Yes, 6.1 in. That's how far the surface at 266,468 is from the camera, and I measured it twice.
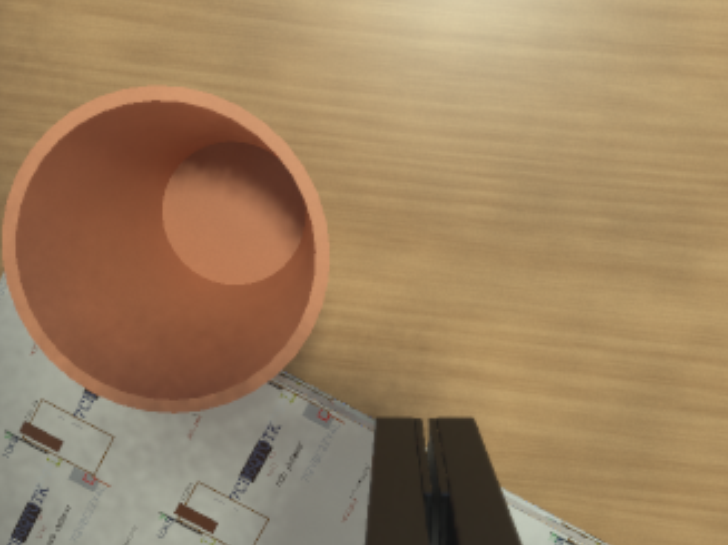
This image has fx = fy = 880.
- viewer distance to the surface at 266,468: 6.1 in.
